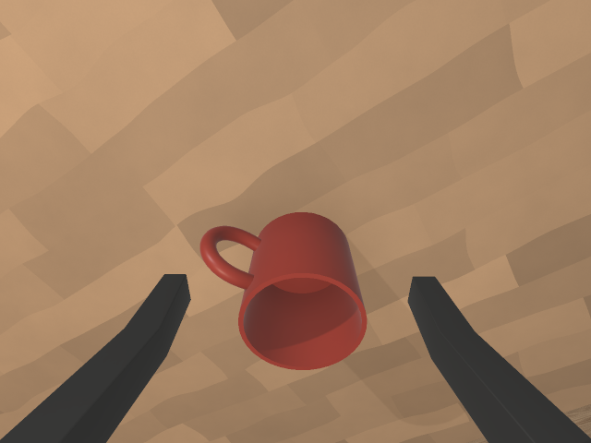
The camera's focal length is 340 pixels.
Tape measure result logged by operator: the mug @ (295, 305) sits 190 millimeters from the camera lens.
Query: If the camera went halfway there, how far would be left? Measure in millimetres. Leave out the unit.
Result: 95
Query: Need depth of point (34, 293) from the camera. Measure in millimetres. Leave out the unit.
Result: 206
